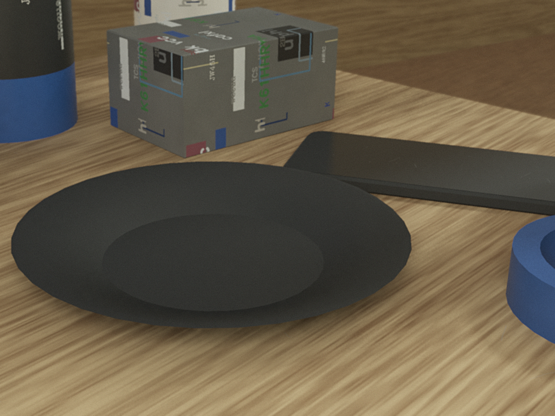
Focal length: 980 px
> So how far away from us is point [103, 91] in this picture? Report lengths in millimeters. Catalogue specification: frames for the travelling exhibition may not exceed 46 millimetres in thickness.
713 millimetres
